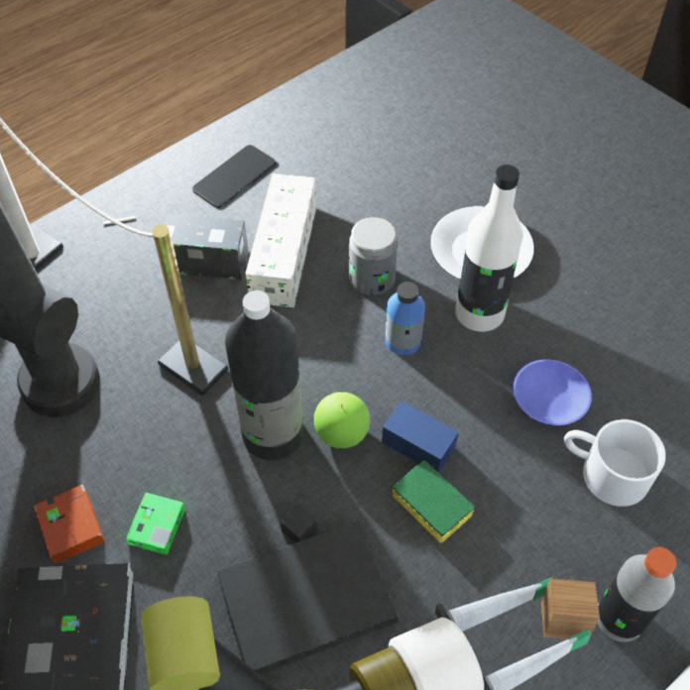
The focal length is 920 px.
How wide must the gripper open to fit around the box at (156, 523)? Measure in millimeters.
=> 58 mm.
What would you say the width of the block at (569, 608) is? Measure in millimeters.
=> 56 mm.
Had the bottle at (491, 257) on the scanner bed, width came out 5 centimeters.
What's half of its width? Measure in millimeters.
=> 25 mm.
